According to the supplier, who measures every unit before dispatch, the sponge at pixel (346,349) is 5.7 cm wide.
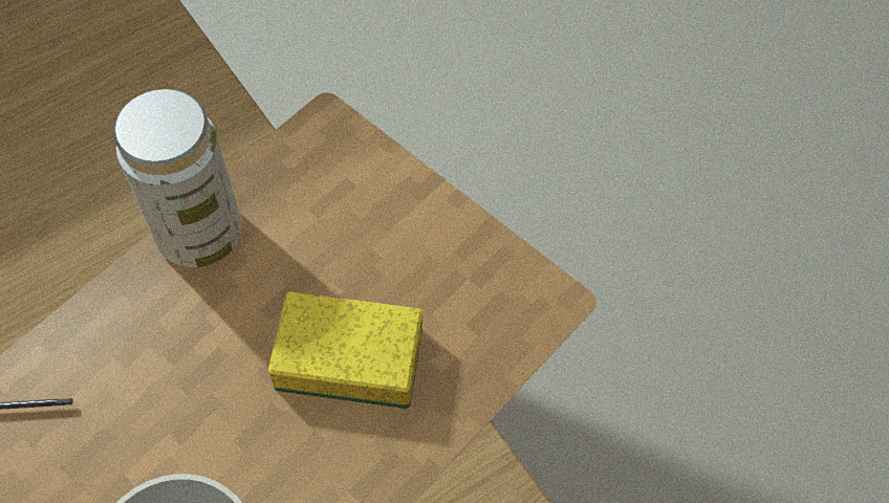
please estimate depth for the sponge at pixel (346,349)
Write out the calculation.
True size = 5.7 cm (given)
Endpoints: (338, 398), (352, 299)
Apparent size = √((352 - 338)² + (398 - 299)²) = 100 px
Focal length ≈ 1080 px
Depth = focal length × true size / apparent size = 1080 × 5.7 / 100 = 61.6 cm
